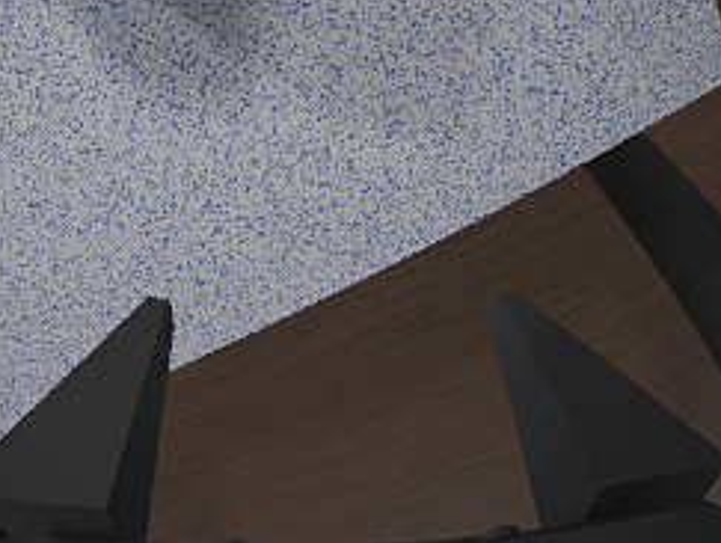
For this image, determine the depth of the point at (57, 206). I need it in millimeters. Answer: 230 millimetres
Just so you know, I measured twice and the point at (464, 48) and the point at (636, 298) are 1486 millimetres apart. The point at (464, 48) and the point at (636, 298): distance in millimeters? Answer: 1486 millimetres
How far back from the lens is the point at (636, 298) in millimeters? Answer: 1518 millimetres
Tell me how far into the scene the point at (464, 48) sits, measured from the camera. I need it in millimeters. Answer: 206 millimetres
